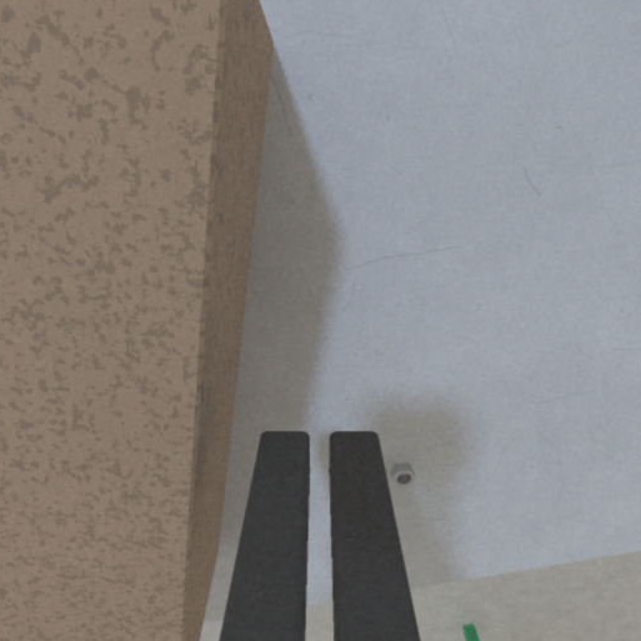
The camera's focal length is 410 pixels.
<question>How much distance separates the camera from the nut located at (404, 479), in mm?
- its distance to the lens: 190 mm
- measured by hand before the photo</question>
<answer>190 mm</answer>
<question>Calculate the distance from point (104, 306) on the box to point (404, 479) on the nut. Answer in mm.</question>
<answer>160 mm</answer>
